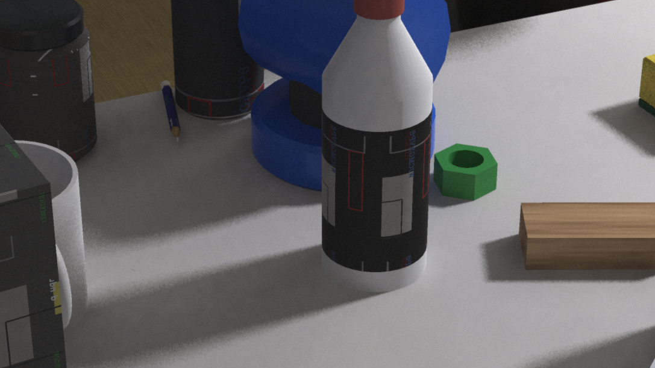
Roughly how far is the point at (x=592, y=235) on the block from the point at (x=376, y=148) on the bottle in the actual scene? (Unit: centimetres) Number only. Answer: 16.2
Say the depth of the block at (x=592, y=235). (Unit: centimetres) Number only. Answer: 111.5
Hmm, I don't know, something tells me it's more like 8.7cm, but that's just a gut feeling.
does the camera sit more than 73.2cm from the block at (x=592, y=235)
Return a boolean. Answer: true
